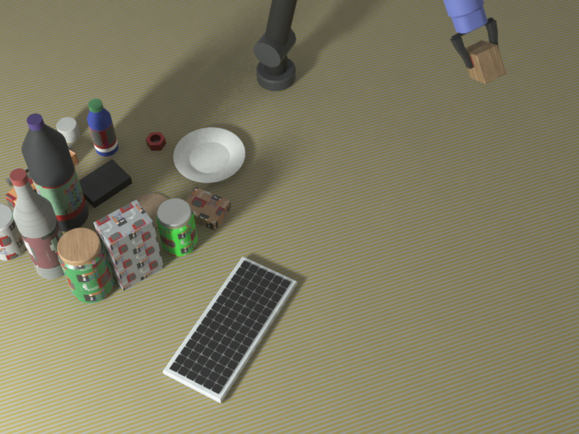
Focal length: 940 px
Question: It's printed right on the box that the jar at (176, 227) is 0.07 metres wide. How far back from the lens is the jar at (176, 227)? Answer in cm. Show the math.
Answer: Actual size ≈ 7.0 cm, as given
Opposite edges: (159, 231), (194, 223)
Apparent size = √((194 - 159)² + (231 - 223)²) = 36 px
Distance = focal length · actual size / apparent size = 940 · 7.0 / 36 = 182.8 cm
